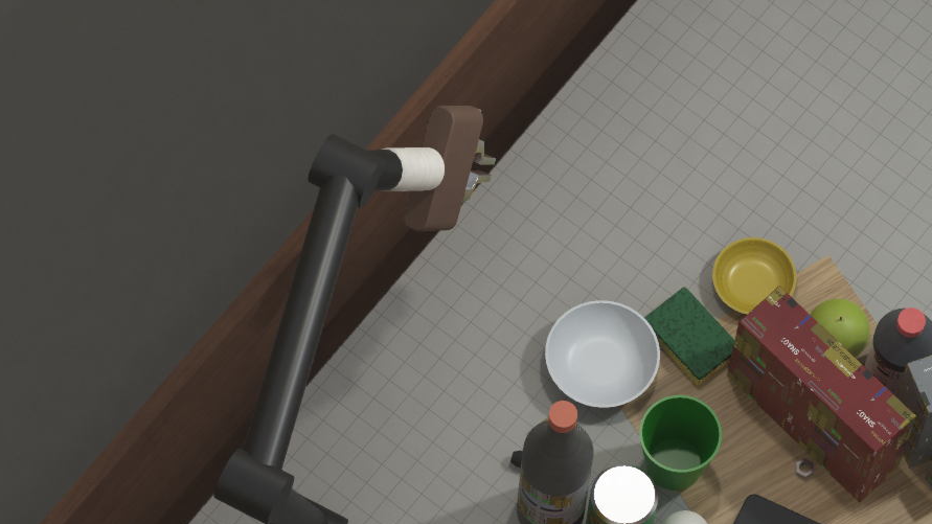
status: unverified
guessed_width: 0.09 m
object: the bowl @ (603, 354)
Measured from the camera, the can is 4.89 m away.
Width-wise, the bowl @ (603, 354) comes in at 0.13 m.
